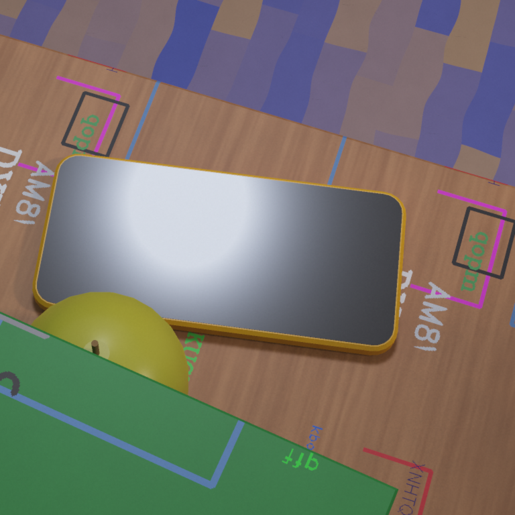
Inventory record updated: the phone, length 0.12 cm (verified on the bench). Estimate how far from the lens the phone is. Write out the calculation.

0.12 cm can't be right, so I'll go by the picture.
Actual size ≈ 15.2 cm
Opposite edges: (43, 229), (401, 276)
Size in the image = √((401 - 43)² + (276 - 229)²) = 361 px
Focal length ≈ 1280 px
Distance = focal length × actual size / size in the image = 1280 × 15.2 / 361 = 53.9 cm
